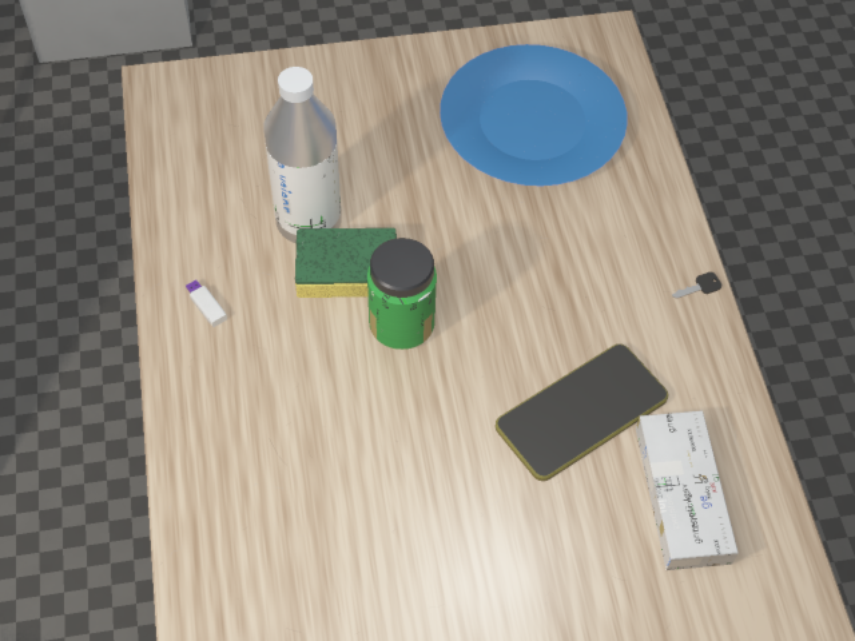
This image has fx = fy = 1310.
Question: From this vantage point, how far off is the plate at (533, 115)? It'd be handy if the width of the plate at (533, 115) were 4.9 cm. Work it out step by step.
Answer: Physical size ≈ 19.3 cm
Opposite edges: (440, 114), (625, 114)
Size in pixels = 625 − 440 = 185 px
Distance from the camera = focal length × physical size ÷ size in pixels = 1310 × 19.3 ÷ 185 = 136.7 cm
